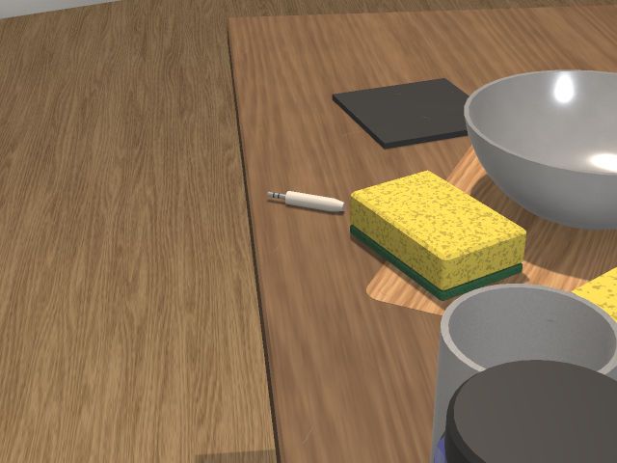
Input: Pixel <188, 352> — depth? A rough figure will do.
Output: about 176 cm
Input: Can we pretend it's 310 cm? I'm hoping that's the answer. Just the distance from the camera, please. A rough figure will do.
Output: about 176 cm
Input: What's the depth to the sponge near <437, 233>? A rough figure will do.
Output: about 60 cm
